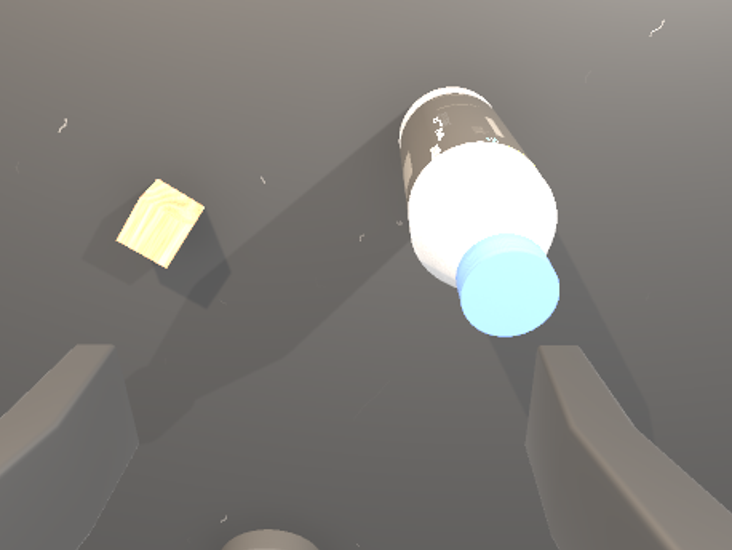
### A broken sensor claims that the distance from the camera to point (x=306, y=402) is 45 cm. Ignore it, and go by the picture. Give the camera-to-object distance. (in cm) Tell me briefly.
Roughly 42.3 cm from the viewpoint.

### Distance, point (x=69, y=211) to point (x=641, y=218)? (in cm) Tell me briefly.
Around 33.5 cm.

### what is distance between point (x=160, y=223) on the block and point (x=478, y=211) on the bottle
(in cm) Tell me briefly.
~19.4 cm

